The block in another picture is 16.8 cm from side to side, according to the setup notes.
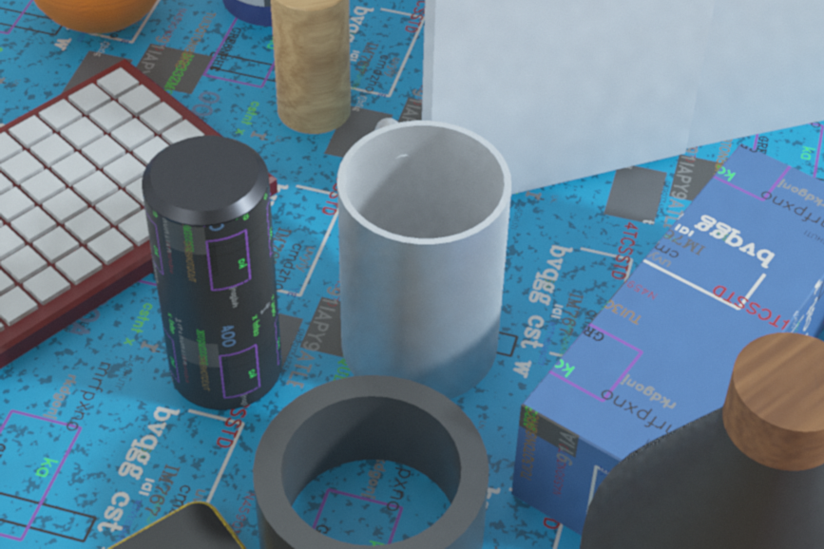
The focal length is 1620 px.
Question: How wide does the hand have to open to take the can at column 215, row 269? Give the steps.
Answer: Depth ~ 70.4 cm
Edge pixels: (155, 278), (274, 266)
Apparent span = sqrt((274 - 155)**2 + (278 - 266)**2) = 120 px
True span = depth * apparent span / focal length = 70.4 * 120 / 1620 = 5.2 cm
